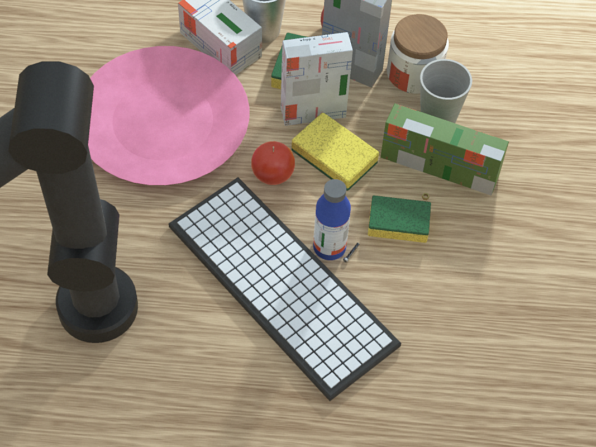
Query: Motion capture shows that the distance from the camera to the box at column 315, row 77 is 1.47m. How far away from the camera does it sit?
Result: 1.47m.
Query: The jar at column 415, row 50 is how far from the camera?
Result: Approximately 1.51m.
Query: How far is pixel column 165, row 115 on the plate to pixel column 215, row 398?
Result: Approximately 0.39m.
